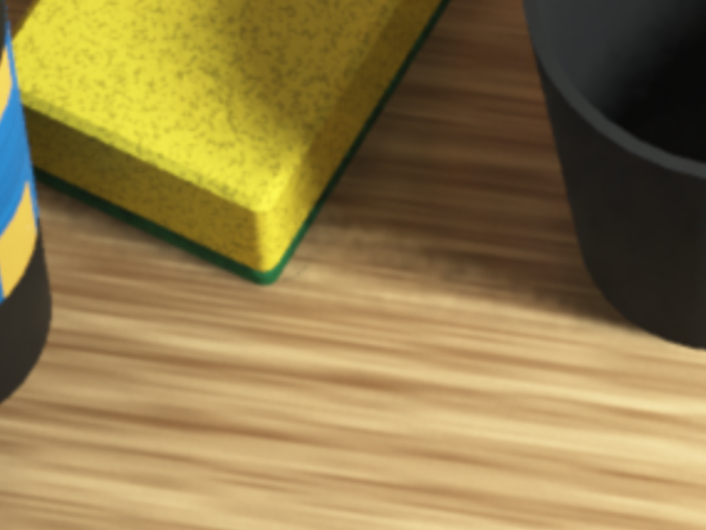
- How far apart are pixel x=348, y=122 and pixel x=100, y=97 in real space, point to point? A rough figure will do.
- roughly 5 centimeters
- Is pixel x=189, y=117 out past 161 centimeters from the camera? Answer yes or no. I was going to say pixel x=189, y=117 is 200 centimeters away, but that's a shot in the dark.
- no
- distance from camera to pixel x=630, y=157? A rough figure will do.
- That's 86 centimeters.
